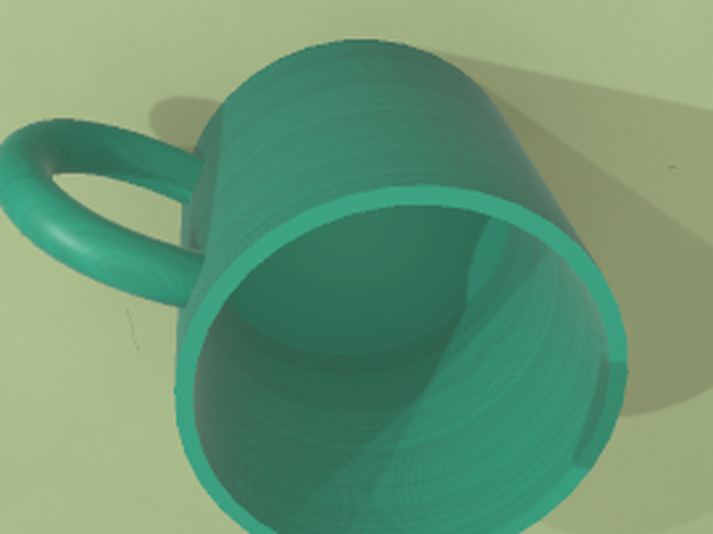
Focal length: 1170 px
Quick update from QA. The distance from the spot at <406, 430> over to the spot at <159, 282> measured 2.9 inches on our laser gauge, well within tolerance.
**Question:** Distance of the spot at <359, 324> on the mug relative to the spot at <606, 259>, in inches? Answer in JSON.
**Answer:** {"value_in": 2.2}

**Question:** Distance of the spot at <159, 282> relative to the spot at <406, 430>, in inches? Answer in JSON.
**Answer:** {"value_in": 2.9}

